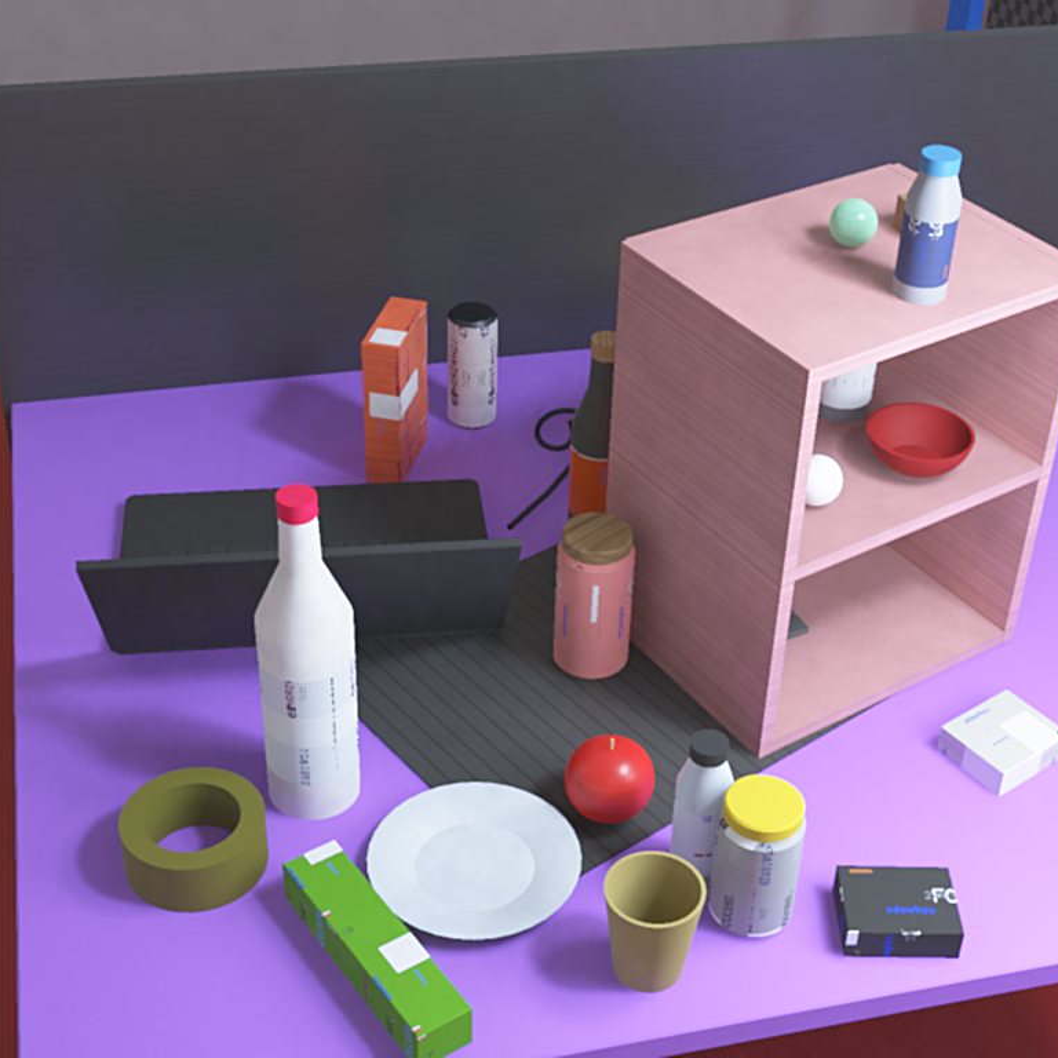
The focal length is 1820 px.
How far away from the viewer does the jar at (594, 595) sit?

1.59m

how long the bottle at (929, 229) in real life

0.12m

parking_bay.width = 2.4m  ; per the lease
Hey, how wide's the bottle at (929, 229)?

0.04m

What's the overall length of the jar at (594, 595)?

0.15m

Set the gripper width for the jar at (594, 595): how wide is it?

0.07m

